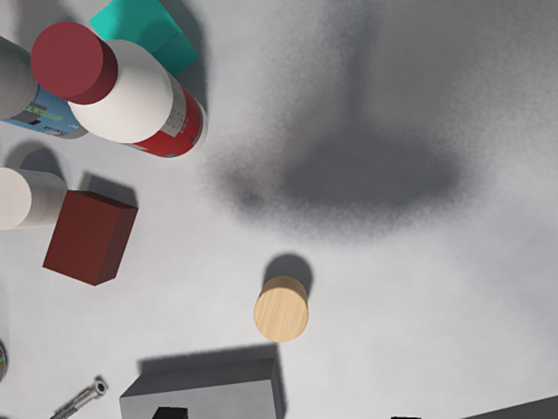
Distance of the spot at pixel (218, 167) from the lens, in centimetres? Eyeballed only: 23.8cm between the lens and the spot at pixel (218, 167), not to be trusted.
28.9 cm
